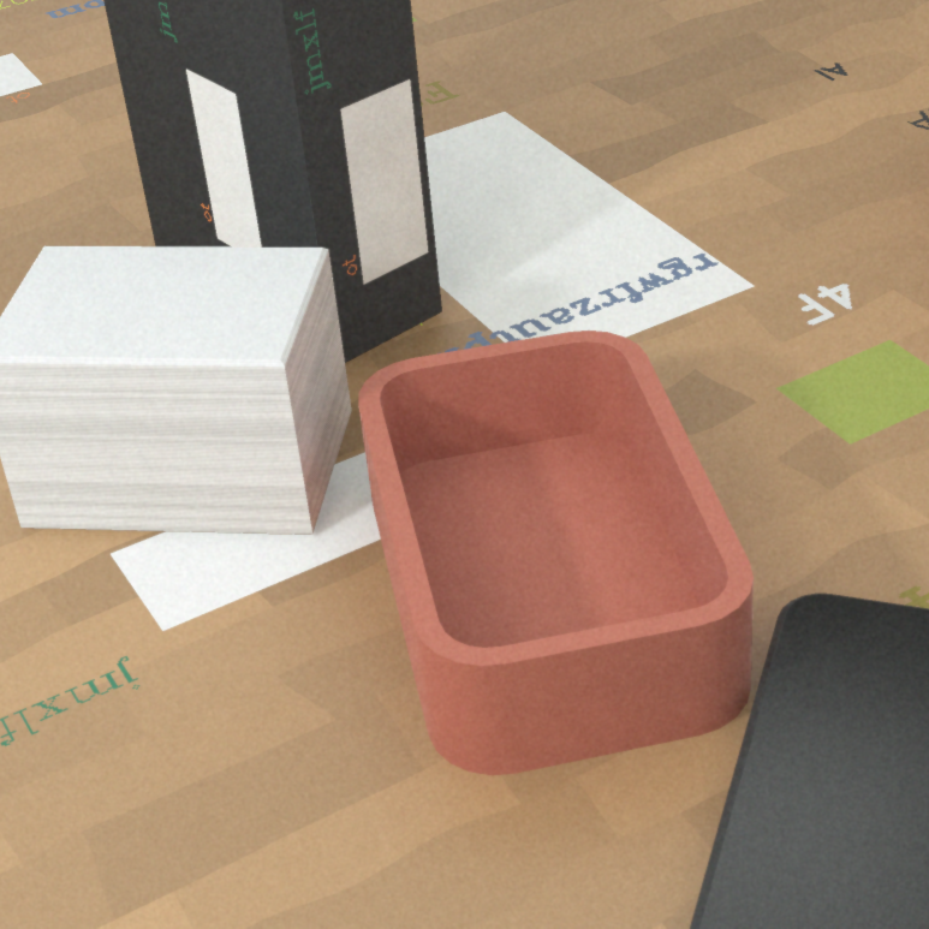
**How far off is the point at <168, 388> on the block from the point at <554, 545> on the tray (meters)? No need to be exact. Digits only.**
0.09

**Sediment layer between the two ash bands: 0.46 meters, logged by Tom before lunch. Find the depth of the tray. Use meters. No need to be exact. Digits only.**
0.41

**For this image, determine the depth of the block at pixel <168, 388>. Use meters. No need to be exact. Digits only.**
0.4

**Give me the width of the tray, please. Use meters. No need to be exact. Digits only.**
0.07

